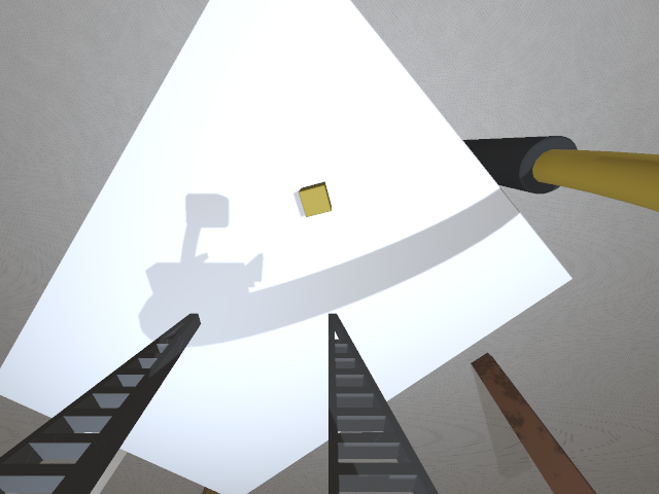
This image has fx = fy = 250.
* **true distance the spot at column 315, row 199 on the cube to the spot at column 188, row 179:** 22.8 centimeters
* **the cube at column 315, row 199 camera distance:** 39.5 centimeters
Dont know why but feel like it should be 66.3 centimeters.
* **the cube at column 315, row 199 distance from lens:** 39.5 centimeters
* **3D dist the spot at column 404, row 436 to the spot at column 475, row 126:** 145.7 centimeters
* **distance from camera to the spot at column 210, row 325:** 54.8 centimeters
